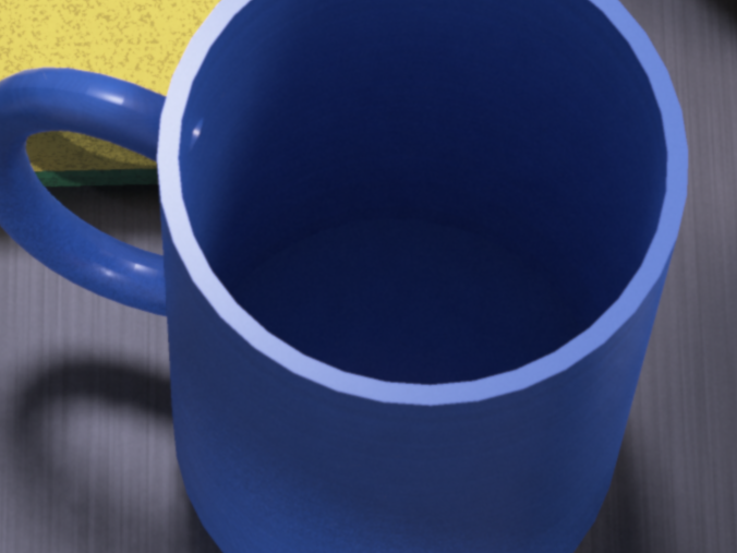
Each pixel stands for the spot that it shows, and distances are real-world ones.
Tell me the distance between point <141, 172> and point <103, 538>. It's about 2.6 inches.
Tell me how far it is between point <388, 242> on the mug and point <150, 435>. Around 2.2 inches, point to point.
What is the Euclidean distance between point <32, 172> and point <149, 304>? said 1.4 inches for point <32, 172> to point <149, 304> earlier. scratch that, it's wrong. About 1.3 inches.
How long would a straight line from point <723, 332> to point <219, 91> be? I'd say 5.1 inches.
